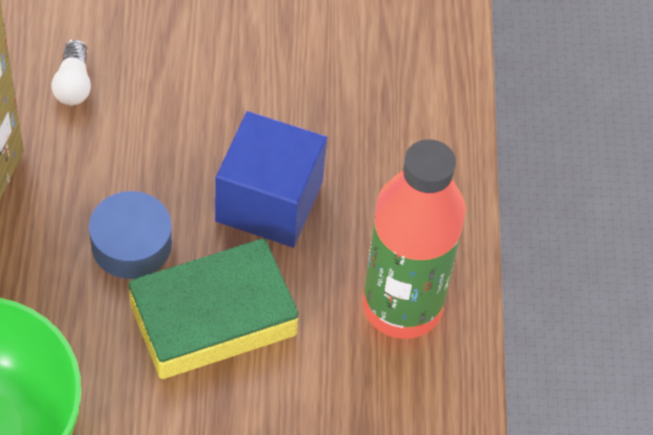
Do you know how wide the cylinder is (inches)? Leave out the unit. 2
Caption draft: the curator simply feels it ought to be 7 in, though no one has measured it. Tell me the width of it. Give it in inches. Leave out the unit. 2
